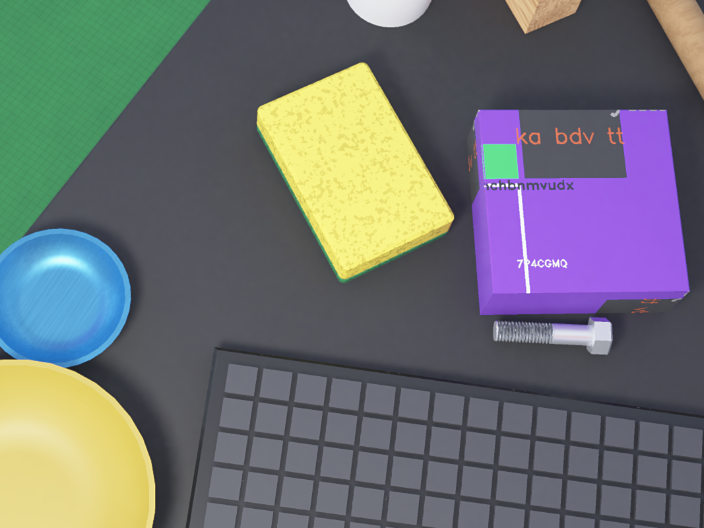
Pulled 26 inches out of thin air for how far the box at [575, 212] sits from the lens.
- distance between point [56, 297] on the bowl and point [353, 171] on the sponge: 7.1 inches
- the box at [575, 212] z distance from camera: 30.1 inches
